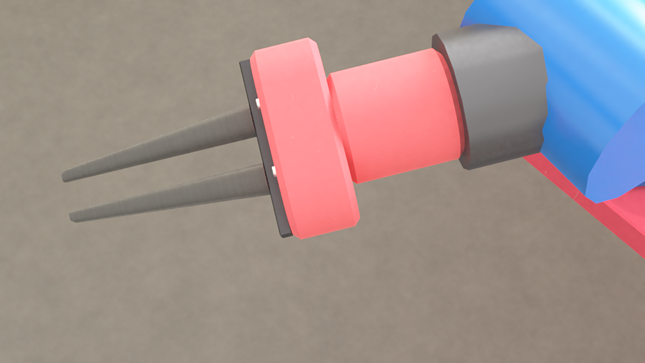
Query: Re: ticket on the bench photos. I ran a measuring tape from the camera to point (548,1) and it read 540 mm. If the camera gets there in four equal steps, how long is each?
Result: 135 mm
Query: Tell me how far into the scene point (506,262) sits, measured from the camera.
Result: 2157 mm
